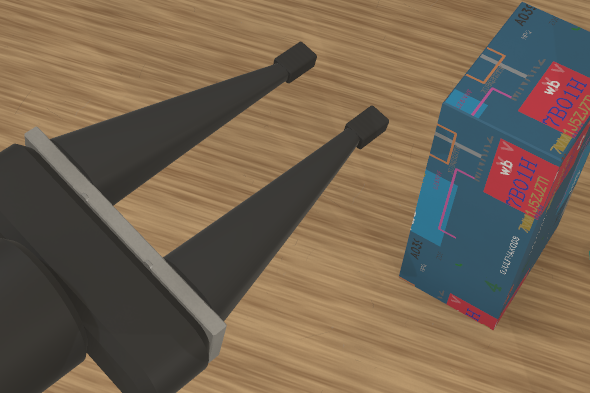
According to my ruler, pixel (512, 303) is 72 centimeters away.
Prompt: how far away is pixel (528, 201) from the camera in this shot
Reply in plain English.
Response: The depth of pixel (528, 201) is 60.4 centimeters.

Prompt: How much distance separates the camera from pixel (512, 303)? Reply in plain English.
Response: The z-distance from the camera to pixel (512, 303) is 72 centimeters.

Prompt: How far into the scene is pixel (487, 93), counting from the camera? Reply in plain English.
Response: The range from the camera to pixel (487, 93) is 59.5 centimeters.

